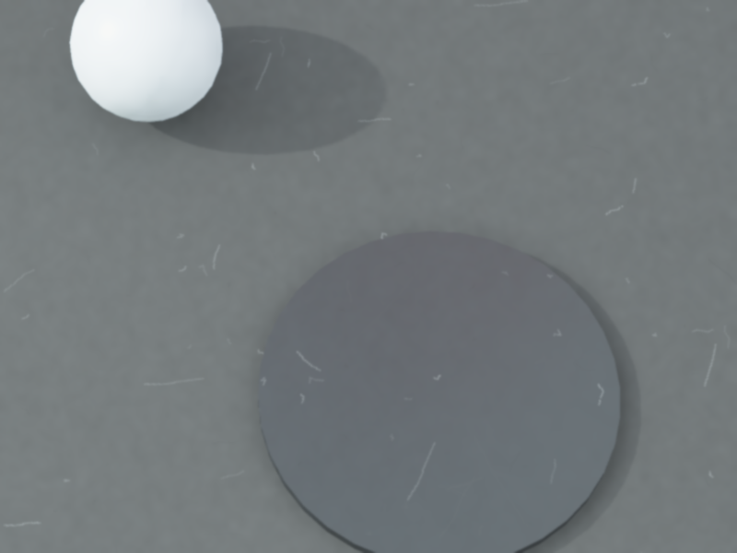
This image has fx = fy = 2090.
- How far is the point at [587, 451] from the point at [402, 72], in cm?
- 13.1 centimeters
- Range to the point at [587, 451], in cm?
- 56.3 centimeters
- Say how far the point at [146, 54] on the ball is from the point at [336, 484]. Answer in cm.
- 12.9 centimeters
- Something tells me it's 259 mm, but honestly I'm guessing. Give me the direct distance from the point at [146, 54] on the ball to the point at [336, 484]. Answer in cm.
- 12.9 centimeters
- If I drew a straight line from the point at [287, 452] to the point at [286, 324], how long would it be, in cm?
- 3.8 centimeters
